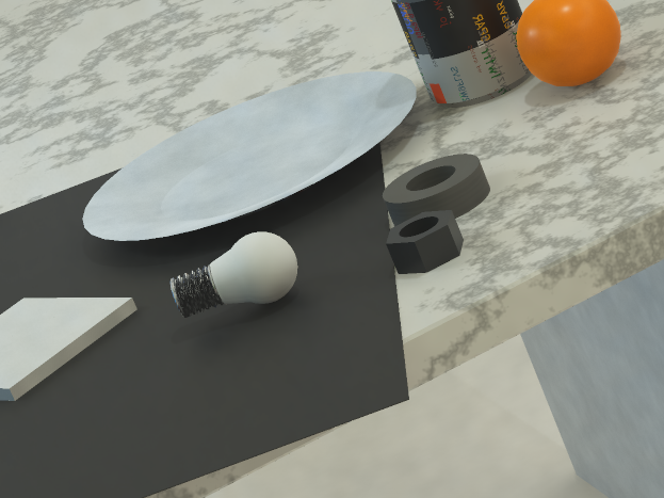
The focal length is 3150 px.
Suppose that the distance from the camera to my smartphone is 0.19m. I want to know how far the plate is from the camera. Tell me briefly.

It's roughly 2.13m from the lens.

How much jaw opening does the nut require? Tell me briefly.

Somewhere near 0.04m.

